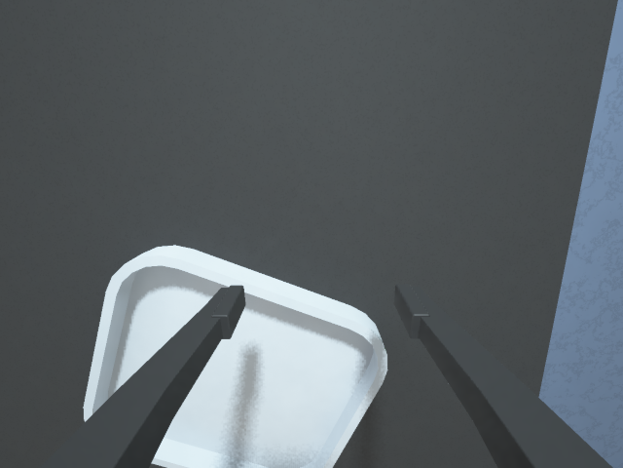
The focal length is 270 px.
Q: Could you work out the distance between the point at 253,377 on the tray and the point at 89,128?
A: 8.6 inches.
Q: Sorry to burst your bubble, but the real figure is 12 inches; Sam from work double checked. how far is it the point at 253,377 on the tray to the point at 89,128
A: 12 inches.
